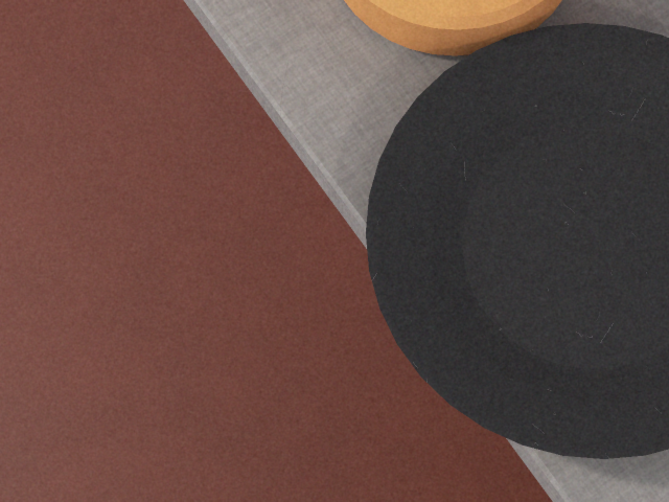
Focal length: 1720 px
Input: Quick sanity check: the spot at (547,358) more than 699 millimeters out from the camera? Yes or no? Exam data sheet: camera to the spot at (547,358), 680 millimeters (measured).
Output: no
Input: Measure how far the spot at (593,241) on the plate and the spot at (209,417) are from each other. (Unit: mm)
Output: 831 millimeters
